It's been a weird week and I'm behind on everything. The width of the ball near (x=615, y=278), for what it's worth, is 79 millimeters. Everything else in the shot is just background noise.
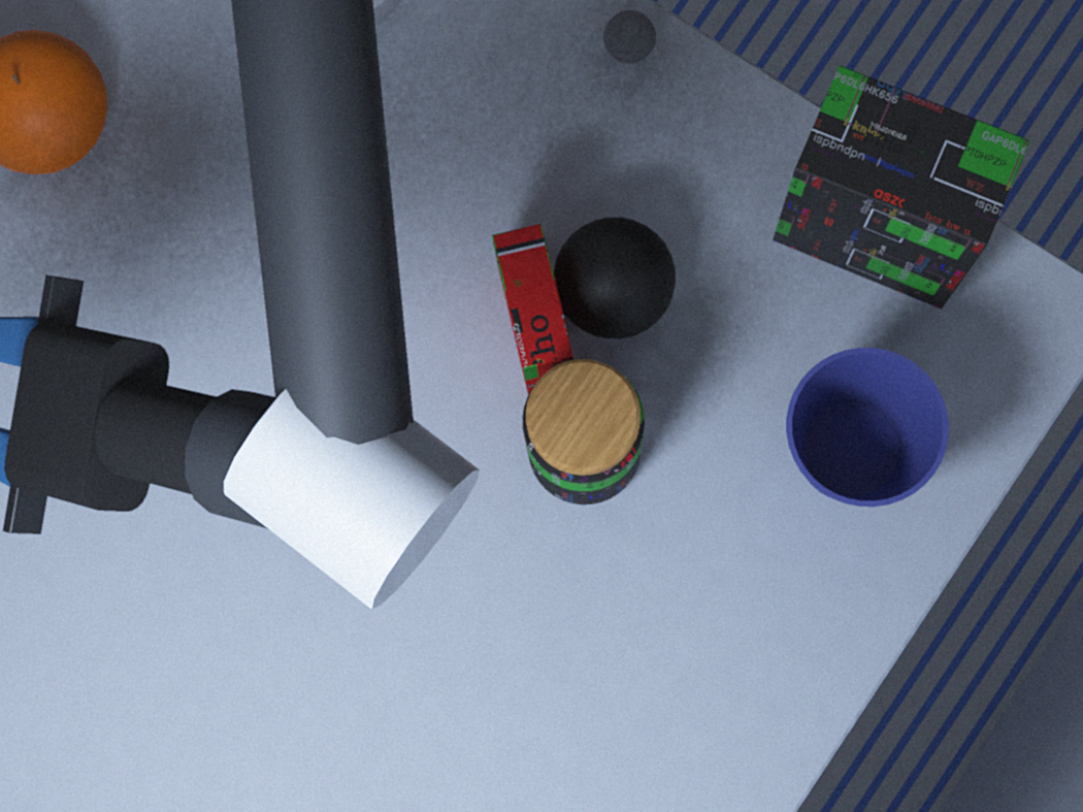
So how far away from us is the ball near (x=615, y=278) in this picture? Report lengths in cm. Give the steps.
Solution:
Actual size = 7.9 cm (from the question)
Endpoints: (558, 291), (674, 264)
Size in the image = √((674 − 558)² + (291 − 264)²) = 119 px
Focal length ≈ 2280 px
Distance from the camera = focal length × actual size / size in the image = 2280 × 7.9 / 119 = 151.4 cm
